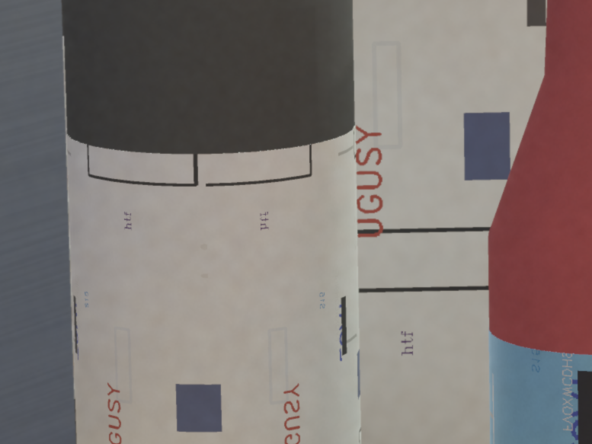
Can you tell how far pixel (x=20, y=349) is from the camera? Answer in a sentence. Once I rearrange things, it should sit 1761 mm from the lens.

That's 1684 mm.

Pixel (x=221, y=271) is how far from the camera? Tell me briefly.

Close to 1061 mm.

